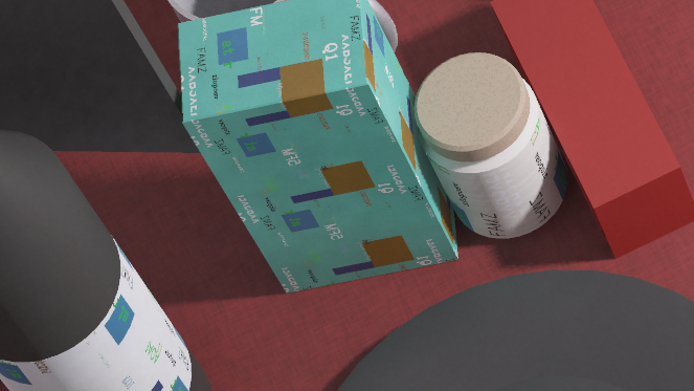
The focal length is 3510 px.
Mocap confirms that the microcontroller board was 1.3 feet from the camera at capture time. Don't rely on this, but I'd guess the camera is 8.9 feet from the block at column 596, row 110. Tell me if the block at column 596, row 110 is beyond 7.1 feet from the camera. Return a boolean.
false
